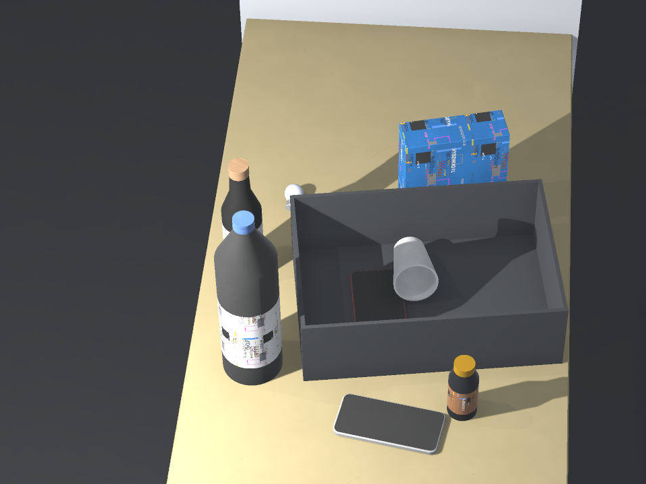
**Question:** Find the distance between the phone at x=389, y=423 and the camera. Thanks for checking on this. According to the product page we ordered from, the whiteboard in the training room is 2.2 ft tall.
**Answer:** Approx. 9.4 ft.

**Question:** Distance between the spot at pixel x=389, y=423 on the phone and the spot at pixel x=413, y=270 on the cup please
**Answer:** Approx. 1 ft.

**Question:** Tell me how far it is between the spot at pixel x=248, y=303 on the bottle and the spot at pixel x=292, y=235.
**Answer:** Approx. 0.9 ft.

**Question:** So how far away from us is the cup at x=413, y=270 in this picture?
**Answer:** Approx. 10 ft.

